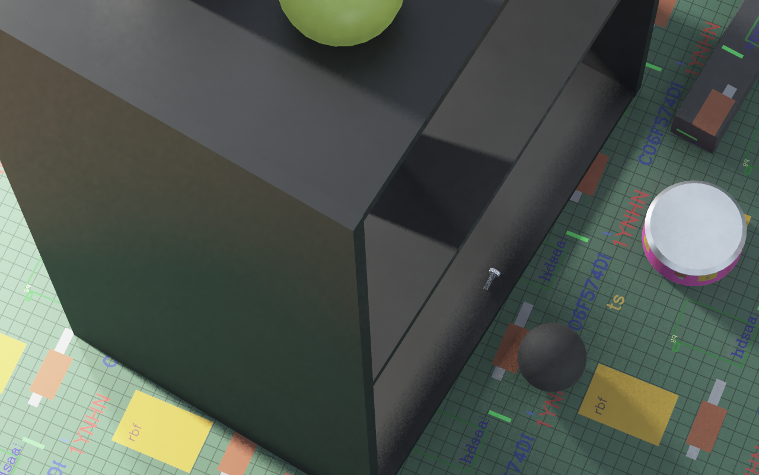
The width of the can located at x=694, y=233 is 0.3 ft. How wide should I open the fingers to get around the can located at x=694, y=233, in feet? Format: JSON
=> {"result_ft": 0.3}
